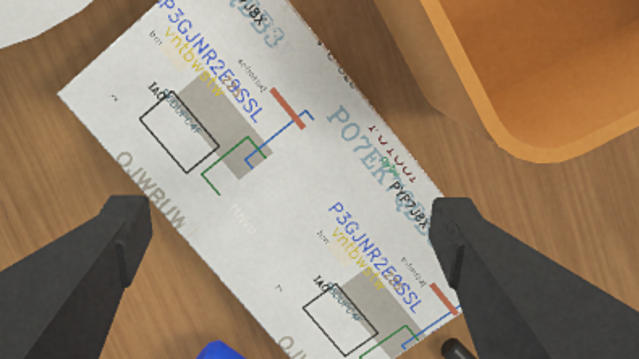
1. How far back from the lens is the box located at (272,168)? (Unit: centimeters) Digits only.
18.6
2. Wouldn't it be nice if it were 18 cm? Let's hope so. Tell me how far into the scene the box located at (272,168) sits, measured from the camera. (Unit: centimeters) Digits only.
18.6
